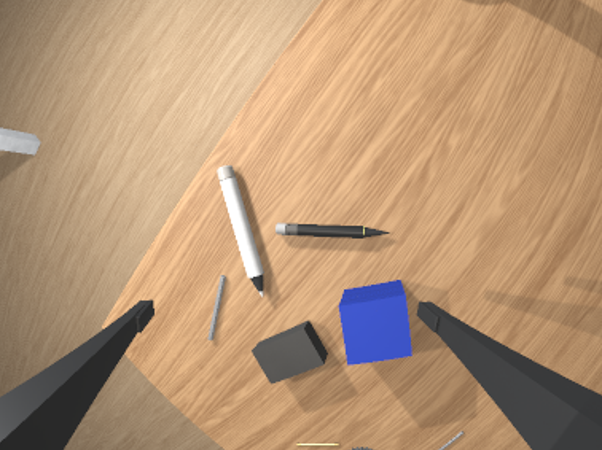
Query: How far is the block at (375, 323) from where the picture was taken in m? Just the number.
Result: 0.231
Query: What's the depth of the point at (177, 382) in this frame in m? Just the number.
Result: 0.326
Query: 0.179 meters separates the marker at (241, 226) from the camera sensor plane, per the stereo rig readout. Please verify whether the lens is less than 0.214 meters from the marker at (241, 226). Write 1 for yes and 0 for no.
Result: 1
